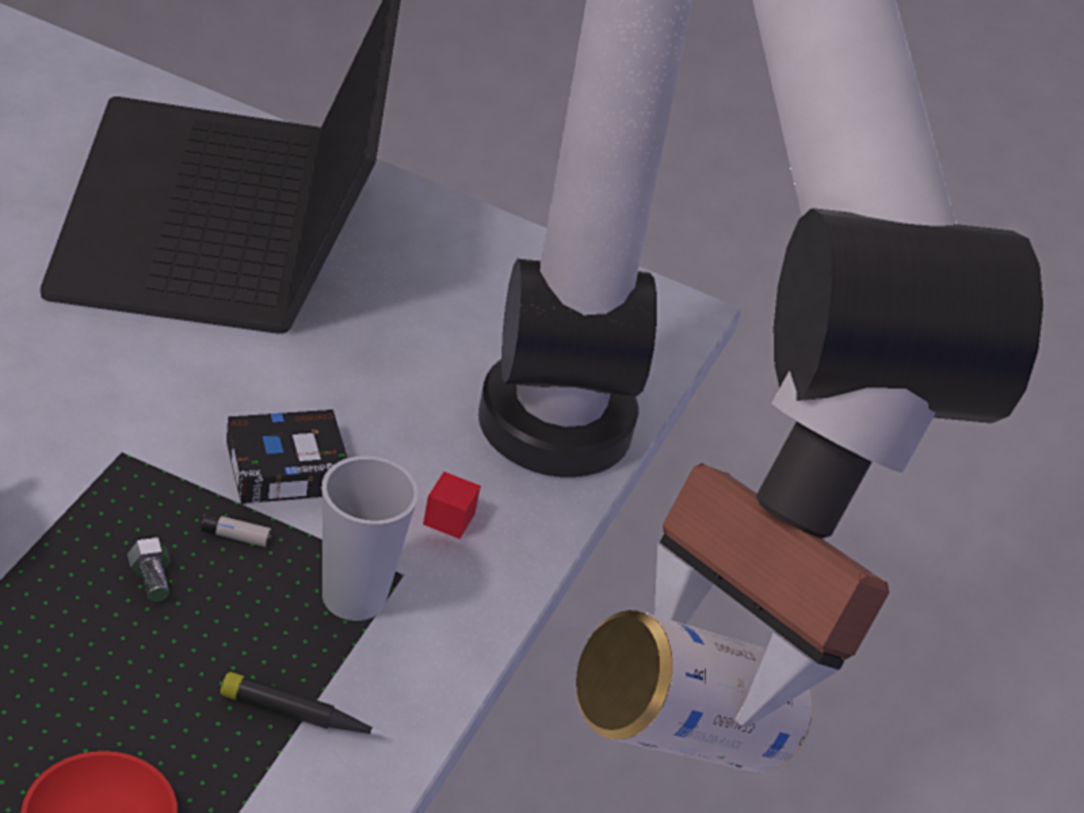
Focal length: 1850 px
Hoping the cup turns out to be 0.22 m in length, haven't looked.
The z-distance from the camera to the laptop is 1.67 m.
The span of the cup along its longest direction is 0.12 m.
